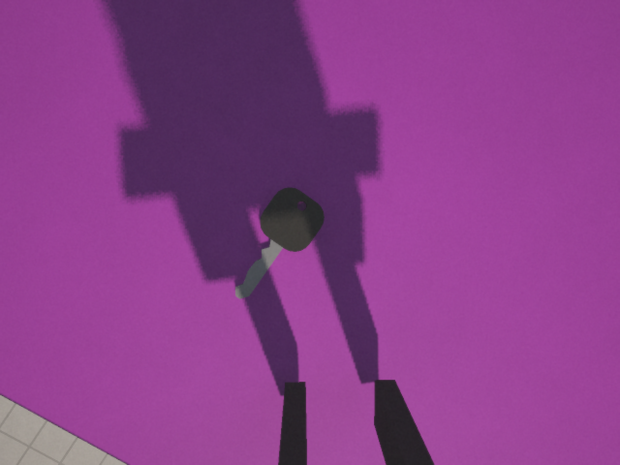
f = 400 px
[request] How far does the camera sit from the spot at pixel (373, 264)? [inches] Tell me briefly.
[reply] 6.7 inches or so.
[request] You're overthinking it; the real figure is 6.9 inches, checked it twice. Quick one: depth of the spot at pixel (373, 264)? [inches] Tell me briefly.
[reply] That's 6.9 inches.
